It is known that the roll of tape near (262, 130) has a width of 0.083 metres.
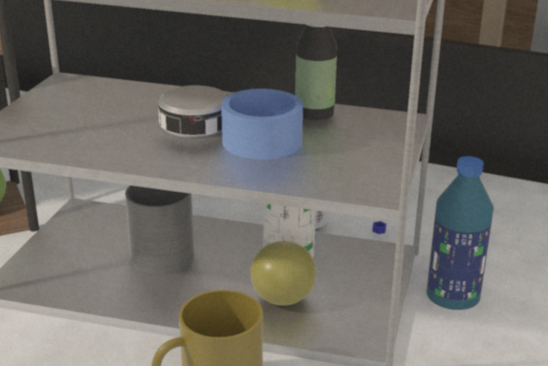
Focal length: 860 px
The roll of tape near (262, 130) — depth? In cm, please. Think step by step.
True size = 8.3 cm (given)
Edges: (222, 123), (302, 123)
Size in the image = 302 - 222 = 80 px
Depth = focal length · true size / size in the image = 860 · 8.3 / 80 = 89.2 cm
